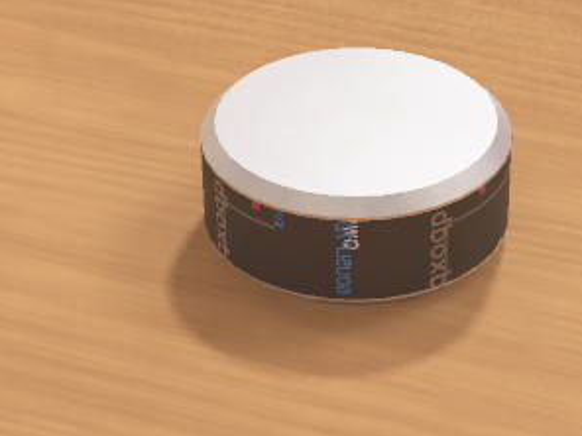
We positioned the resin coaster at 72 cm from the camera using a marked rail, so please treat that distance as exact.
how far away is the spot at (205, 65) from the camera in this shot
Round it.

~70 cm

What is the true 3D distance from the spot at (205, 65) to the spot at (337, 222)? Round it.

~14 cm

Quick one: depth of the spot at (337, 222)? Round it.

~57 cm

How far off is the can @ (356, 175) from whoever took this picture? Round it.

~58 cm

